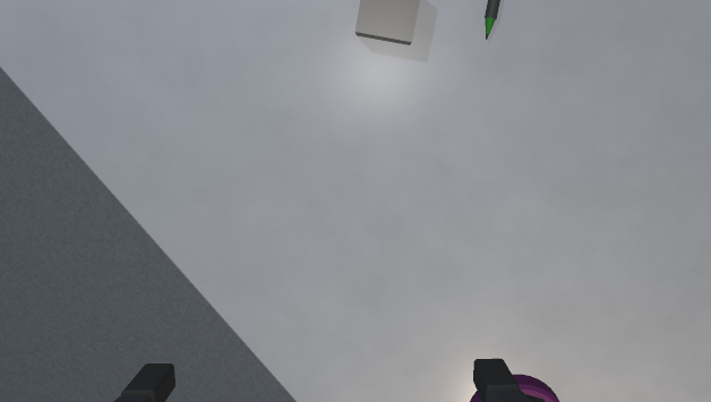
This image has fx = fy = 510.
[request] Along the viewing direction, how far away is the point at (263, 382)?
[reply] 1.519 meters
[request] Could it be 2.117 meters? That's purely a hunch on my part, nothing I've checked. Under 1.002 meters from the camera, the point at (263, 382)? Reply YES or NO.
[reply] NO
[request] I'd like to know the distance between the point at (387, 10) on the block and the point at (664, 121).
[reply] 0.249 meters
